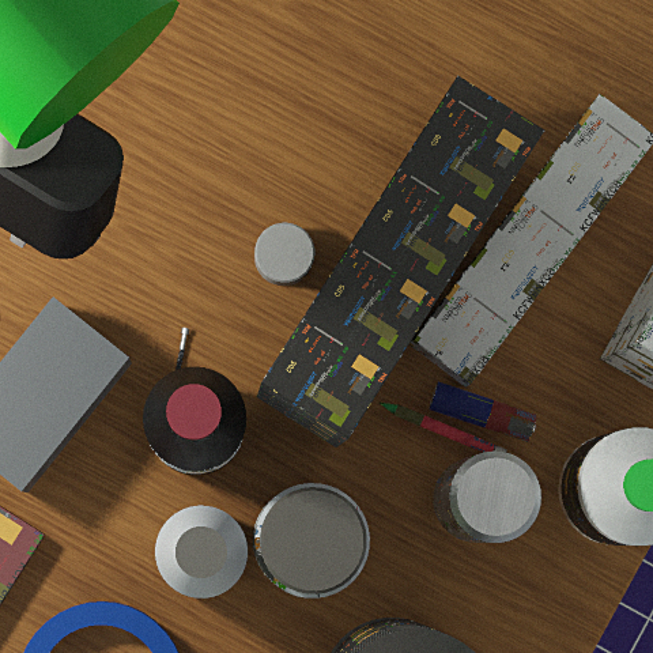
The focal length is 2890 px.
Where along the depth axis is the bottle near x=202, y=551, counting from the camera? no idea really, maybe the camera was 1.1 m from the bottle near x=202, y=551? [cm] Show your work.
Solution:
Physical span: about 5.4 cm
Edges: (155, 552), (246, 552)
Span in pixels = 246 - 155 = 91 px
Depth = focal length * physical span / span in pixels = 2890 * 5.4 / 91 = 171.5 cm
